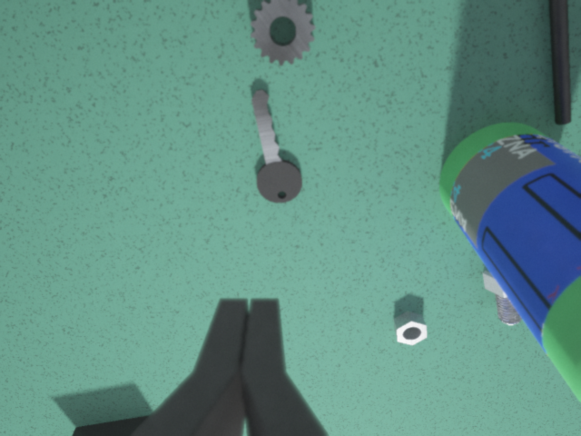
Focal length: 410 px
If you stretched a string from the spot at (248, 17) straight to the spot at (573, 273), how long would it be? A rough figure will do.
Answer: 0.13 metres.
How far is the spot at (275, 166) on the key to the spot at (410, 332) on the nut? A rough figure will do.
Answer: 0.13 metres.
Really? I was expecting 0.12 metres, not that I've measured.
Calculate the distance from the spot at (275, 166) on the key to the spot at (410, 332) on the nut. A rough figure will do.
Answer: 0.13 metres.
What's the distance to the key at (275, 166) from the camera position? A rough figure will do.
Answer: 0.18 metres.
